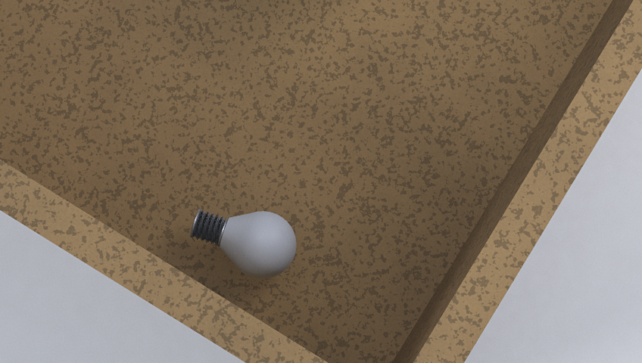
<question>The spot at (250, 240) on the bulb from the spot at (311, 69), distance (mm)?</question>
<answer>approximately 76 mm</answer>
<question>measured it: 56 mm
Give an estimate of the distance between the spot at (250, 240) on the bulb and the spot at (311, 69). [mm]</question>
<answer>56 mm</answer>
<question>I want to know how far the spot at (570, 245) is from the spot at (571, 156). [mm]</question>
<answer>approximately 90 mm</answer>
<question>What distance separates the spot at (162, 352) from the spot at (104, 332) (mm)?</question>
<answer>approximately 17 mm</answer>
